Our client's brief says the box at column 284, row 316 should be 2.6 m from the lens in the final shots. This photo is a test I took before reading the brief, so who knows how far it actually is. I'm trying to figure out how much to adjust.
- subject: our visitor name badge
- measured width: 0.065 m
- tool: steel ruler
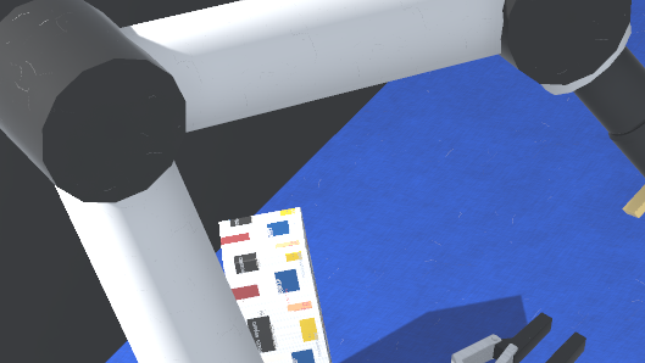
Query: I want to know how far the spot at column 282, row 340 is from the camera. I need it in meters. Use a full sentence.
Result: Along the camera's viewing axis, the spot at column 282, row 340 is 2.8 m out.
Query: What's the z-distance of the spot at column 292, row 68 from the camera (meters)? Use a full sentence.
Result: The spot at column 292, row 68 sits 2.5 m from the camera.
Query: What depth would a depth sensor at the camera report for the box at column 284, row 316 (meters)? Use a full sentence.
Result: The distance between the lens and the box at column 284, row 316 is 2.8 m.
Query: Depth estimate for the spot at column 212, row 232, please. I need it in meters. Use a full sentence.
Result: Relative to the camera, the spot at column 212, row 232 sits at a depth of 3.8 m.
